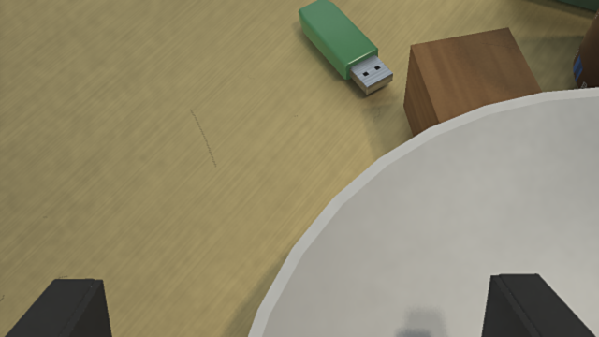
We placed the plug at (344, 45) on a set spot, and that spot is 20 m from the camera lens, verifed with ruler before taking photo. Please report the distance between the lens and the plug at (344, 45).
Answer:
It looks closer to 19.8 centimetres, so I'd double-check that 20 m.
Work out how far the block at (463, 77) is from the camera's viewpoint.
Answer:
15.5 centimetres
